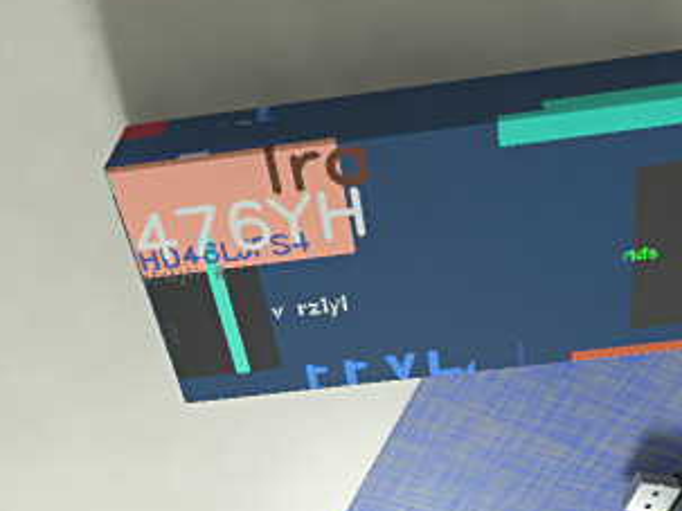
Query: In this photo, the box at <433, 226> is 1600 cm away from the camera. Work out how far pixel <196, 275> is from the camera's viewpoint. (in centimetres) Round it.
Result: approx. 18 cm
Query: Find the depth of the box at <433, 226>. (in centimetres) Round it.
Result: That 1600 cm doesn't fit this picture. I'd estimate 17 cm.
